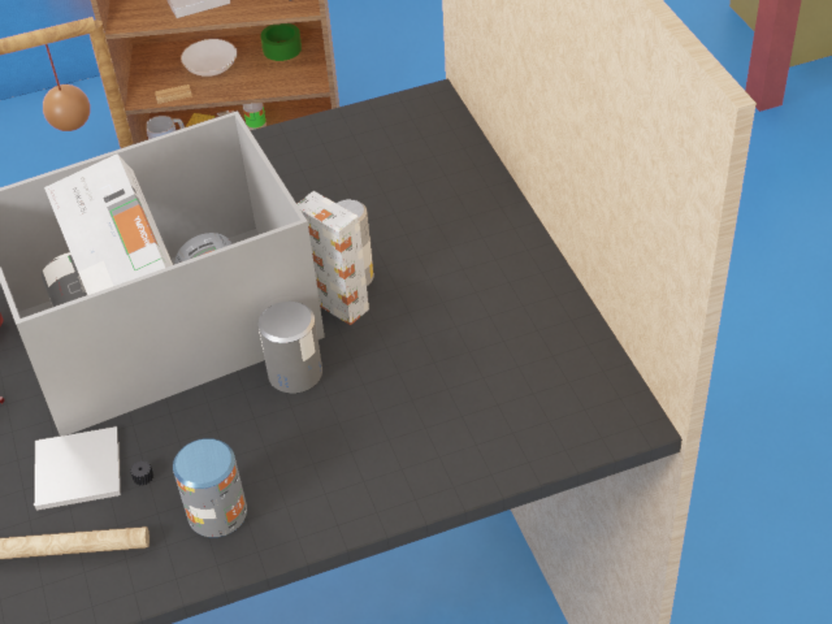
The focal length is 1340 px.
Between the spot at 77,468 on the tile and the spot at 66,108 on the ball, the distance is 52 cm.
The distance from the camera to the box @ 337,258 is 179 cm.
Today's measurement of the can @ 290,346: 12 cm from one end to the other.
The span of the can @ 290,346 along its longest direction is 12 cm.
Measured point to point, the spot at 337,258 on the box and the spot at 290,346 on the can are 14 cm apart.
